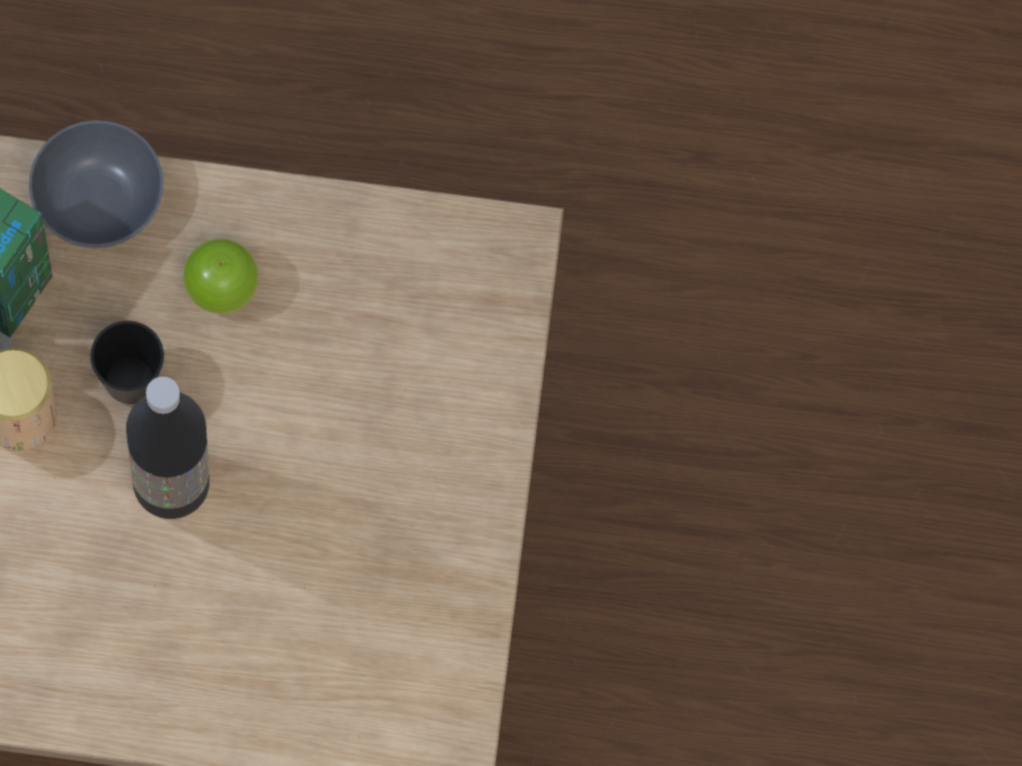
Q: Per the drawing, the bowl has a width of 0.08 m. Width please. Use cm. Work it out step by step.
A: True size = 8.0 cm (your figure)
Answer: 8.0 cm
